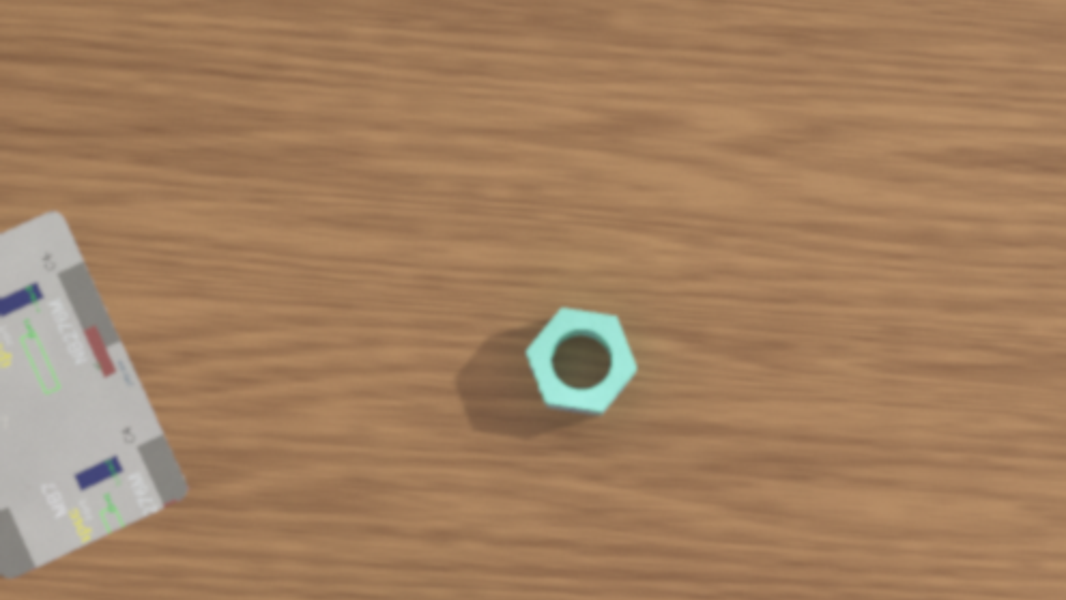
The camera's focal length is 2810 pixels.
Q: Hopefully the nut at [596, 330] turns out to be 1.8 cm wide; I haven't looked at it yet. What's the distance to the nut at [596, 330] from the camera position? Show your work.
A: True span ≈ 2.9 cm
Endpoints: (527, 353), (635, 370)
Apparent span = √((635 − 527)² + (370 − 353)²) = 109 px
Distance from the camera = focal length × true span / apparent span = 2810 × 2.9 / 109 = 74.8 cm
